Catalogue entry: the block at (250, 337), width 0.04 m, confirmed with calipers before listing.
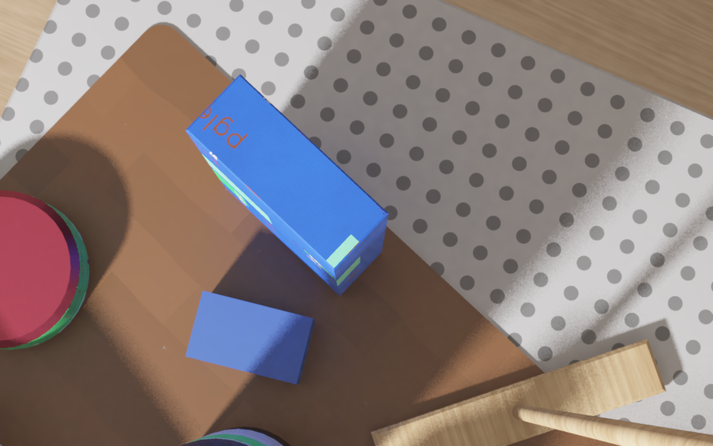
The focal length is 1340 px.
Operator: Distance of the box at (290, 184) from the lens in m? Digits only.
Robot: 0.649
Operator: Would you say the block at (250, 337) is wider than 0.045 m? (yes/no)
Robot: no
